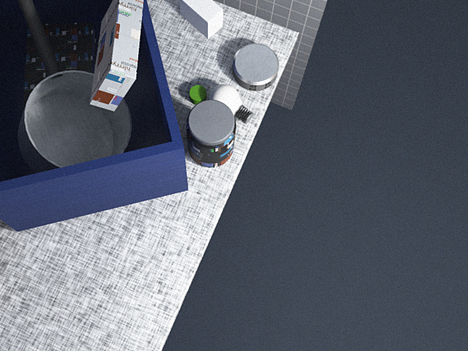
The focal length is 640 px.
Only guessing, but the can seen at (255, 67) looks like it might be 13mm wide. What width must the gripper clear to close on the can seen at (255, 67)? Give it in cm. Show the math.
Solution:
Distance from the camera ≈ 115.4 cm
Edges: (232, 67), (278, 67)
Apparent size = 278 - 232 = 46 px
Physical size = distance from the camera × apparent size / focal length = 115.4 × 46 / 640 = 8.3 cm
